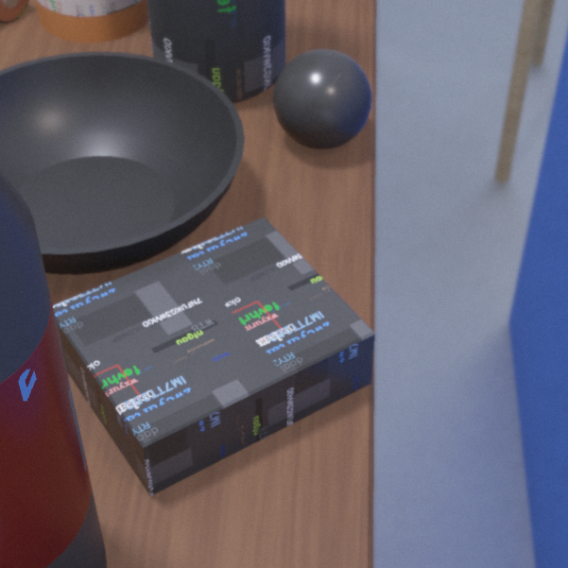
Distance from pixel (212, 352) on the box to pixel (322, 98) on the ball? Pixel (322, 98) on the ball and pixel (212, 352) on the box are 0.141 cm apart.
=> 0.141 cm can't be right. It looks like about 0.141 m.
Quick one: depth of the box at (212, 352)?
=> Roughly 0.374 m
